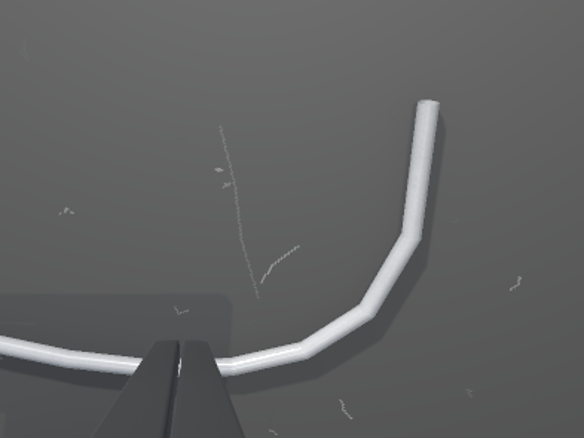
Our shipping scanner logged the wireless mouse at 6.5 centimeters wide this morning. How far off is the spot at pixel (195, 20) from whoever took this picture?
The distance from the camera to the spot at pixel (195, 20) is 16 centimeters.
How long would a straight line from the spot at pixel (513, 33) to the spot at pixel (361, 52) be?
Between the spot at pixel (513, 33) and the spot at pixel (361, 52), the distance is 3.7 centimeters.
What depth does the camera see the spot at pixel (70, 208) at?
The distance between the lens and the spot at pixel (70, 208) is 17.8 centimeters.
